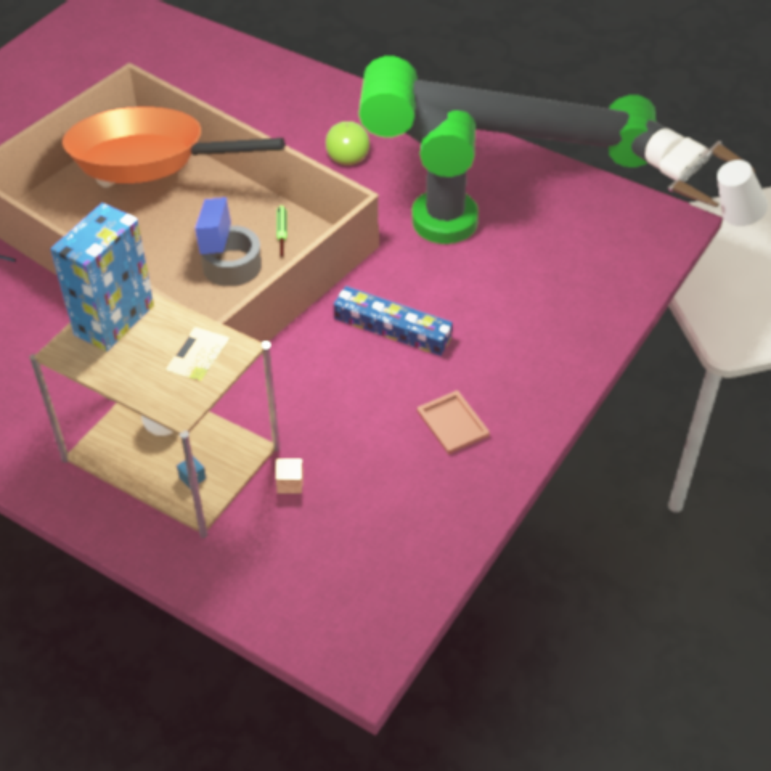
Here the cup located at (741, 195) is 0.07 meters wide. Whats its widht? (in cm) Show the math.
Real size = 7.0 cm (your figure)
So the width is 7.0 cm.
